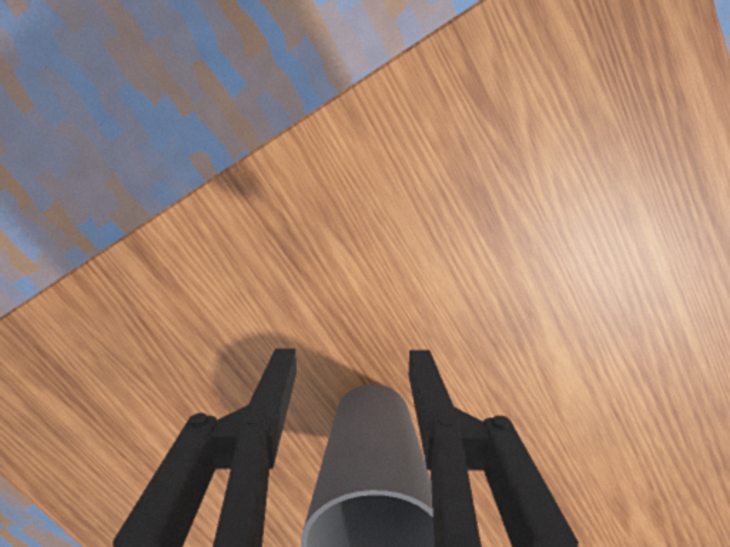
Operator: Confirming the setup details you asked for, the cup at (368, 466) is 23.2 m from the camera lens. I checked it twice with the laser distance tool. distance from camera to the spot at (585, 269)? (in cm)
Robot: 28.7cm
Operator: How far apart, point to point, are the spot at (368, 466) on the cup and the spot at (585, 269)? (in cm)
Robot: 18.5cm
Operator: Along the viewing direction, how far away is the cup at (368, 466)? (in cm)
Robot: 23.2 m can't be right. It looks like about 23.2cm.
